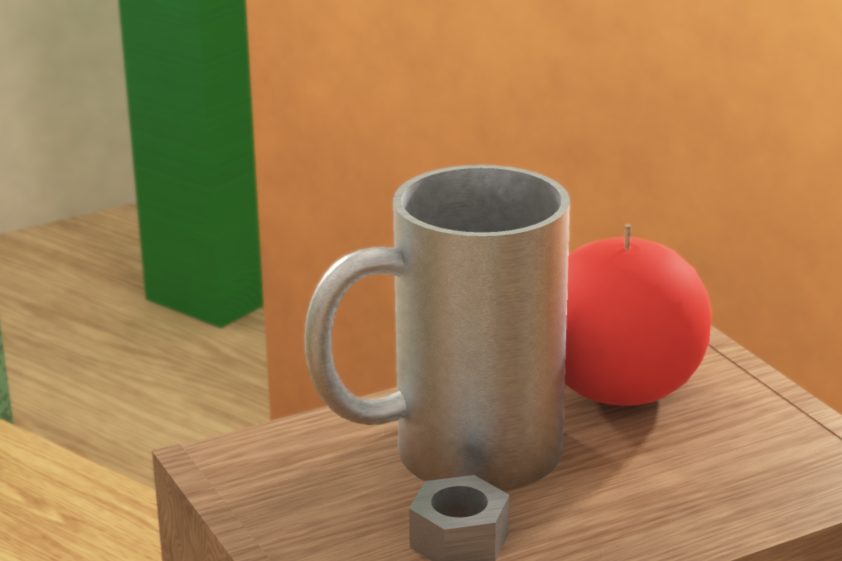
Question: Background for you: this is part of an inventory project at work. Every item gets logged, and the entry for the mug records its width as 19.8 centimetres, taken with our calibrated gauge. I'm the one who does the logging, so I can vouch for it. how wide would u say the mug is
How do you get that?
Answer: Physical size = 19.8 cm (from the question)
Answer: 19.8 cm
